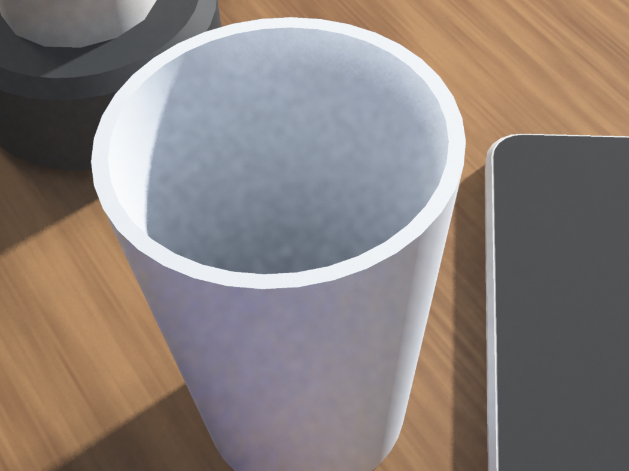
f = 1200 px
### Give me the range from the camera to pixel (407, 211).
24.9 centimetres

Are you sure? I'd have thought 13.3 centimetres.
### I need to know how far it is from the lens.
24.9 centimetres

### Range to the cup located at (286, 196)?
26.7 centimetres

